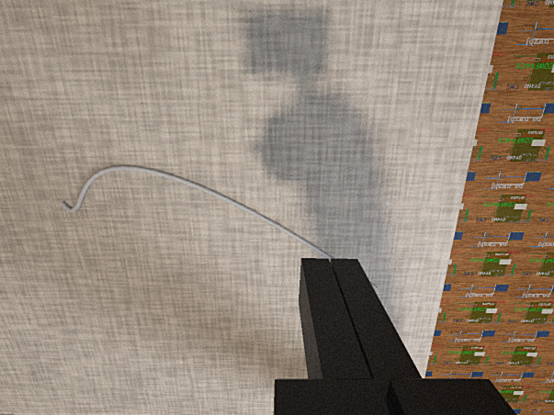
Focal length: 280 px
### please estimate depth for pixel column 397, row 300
32 cm

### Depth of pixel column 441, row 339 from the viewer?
110.9 cm

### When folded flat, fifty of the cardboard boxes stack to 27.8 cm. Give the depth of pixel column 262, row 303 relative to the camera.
32.5 cm

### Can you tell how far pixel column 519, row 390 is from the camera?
118.7 cm

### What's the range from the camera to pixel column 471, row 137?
25.9 cm

